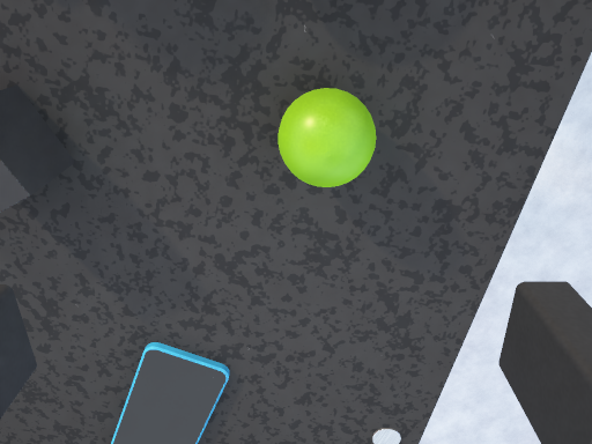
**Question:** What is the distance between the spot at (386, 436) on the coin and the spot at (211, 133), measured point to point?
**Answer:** Roughly 30.8 cm

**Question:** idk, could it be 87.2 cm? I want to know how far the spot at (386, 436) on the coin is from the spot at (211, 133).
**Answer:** Roughly 30.8 cm

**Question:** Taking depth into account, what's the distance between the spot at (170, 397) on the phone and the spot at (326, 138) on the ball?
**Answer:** Roughly 27.7 cm

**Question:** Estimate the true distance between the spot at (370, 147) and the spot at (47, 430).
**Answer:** Roughly 40.2 cm

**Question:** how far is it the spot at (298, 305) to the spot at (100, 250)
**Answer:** Roughly 15.4 cm

